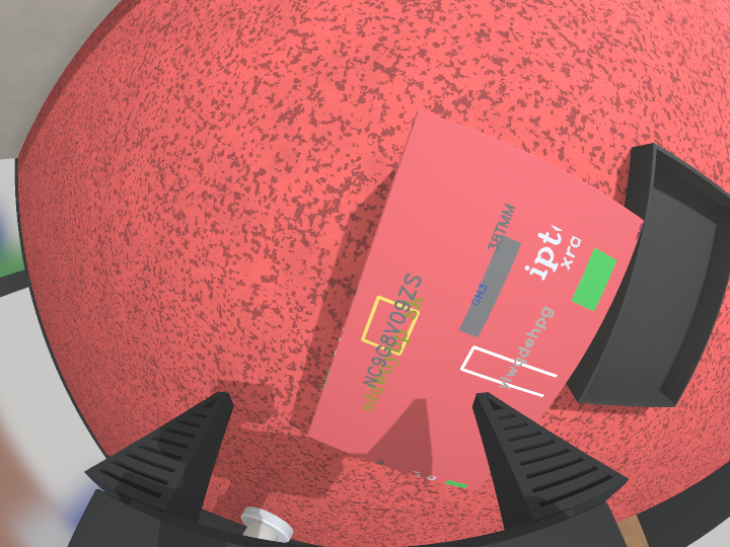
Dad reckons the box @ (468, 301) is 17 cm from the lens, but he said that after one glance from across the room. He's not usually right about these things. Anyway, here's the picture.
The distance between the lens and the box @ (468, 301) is 13 cm.
